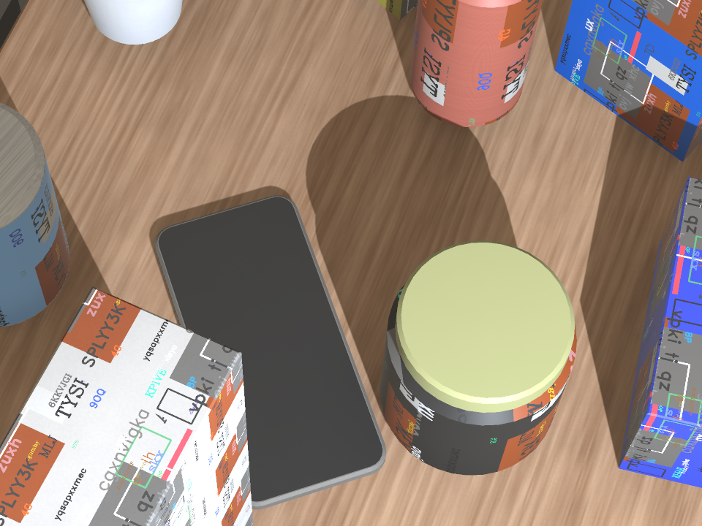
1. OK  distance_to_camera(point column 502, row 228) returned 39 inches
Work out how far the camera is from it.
39 inches.
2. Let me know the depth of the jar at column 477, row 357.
33 inches.
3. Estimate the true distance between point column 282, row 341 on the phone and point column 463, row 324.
5 inches.
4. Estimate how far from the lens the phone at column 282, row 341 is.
37 inches.
